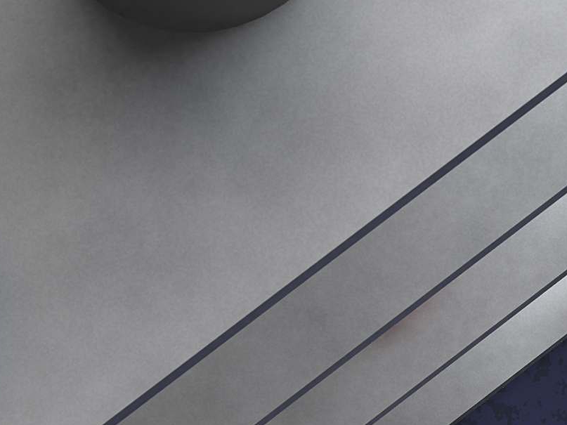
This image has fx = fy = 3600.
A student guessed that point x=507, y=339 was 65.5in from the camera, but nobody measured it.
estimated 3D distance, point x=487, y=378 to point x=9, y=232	22.8in
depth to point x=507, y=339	61.1in
